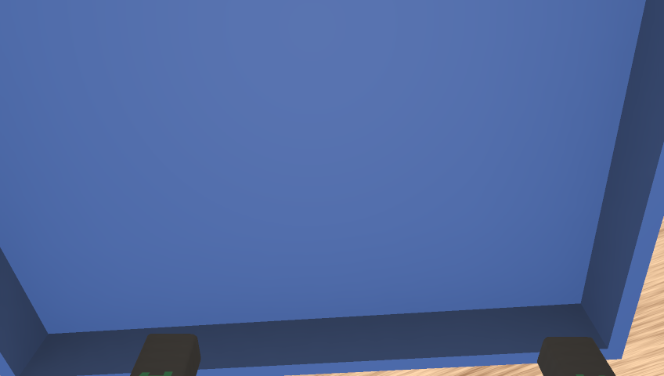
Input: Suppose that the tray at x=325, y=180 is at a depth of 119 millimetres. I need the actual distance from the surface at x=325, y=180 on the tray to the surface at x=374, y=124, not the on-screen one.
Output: 19 millimetres
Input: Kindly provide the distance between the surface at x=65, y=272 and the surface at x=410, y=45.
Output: 112 millimetres
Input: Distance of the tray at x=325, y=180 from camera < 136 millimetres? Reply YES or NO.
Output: YES
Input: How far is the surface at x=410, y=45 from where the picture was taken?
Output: 102 millimetres
